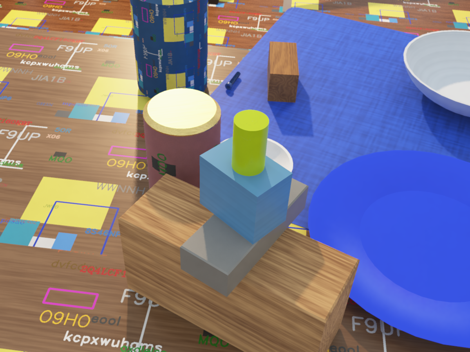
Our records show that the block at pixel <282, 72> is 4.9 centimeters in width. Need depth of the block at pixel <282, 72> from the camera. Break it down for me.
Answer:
Physical span ~ 4.9 cm (as stated)
Edge pixels: (267, 71), (298, 71)
Apparent span = 298 - 267 = 31 px
Focal length ~ 560 px
Depth = focal length * physical span / apparent span = 560 * 4.9 / 31 = 88.5 cm
